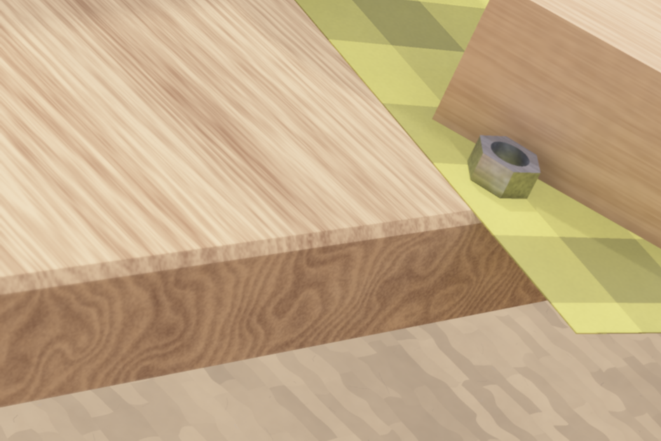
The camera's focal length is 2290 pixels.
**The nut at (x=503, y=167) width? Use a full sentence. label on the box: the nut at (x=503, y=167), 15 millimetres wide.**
The true width of the nut at (x=503, y=167) is 15 millimetres.

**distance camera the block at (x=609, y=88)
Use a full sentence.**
The camera is separated from the block at (x=609, y=88) by 494 millimetres.

